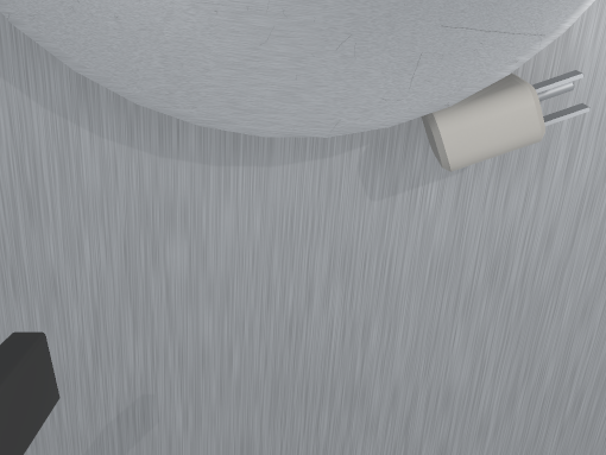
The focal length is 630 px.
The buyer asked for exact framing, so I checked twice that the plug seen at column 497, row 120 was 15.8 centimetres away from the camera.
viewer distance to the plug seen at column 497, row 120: 15.8 centimetres
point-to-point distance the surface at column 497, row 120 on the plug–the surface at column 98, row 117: 11.1 centimetres
